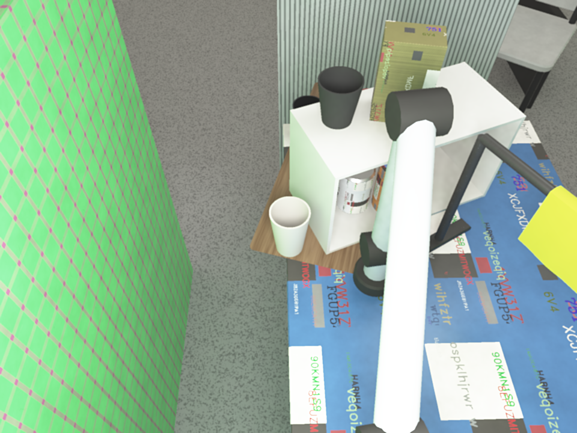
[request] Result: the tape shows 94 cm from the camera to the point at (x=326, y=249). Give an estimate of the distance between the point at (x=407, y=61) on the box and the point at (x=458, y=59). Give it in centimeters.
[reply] Approximately 76.8 cm.
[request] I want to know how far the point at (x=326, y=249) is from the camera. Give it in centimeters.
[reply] 94 cm.
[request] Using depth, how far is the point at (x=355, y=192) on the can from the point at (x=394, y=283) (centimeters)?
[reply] Approximately 43.8 cm.
